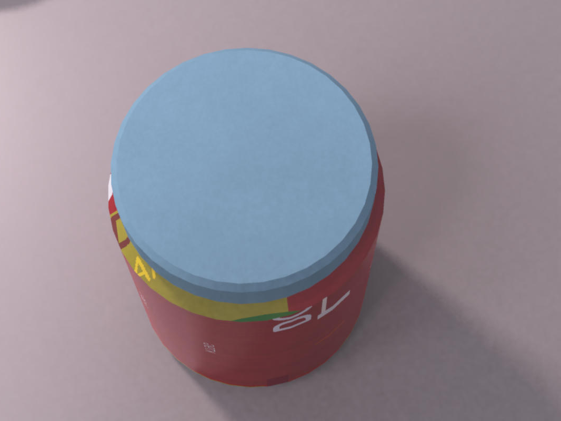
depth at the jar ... 32 cm
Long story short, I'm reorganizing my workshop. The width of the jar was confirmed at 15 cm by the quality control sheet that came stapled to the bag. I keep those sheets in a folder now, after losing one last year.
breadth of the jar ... 15 cm
